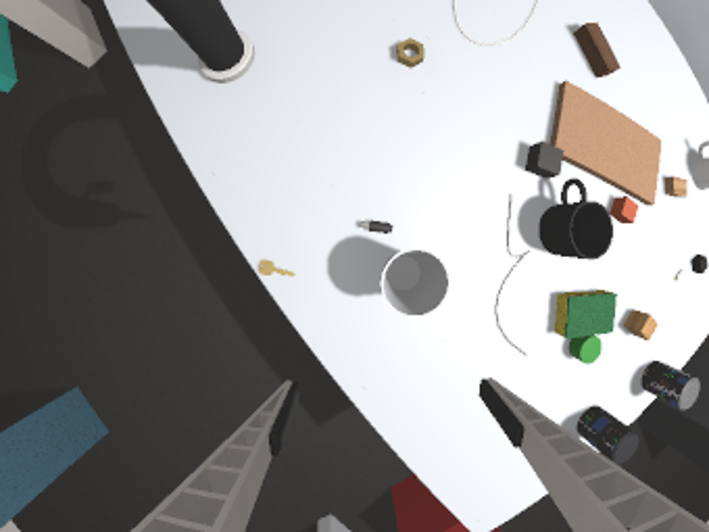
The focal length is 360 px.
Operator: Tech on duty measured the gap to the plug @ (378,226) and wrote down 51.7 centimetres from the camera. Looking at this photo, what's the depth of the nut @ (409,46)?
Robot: 49.7 centimetres
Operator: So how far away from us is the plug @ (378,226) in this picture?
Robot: 51.7 centimetres
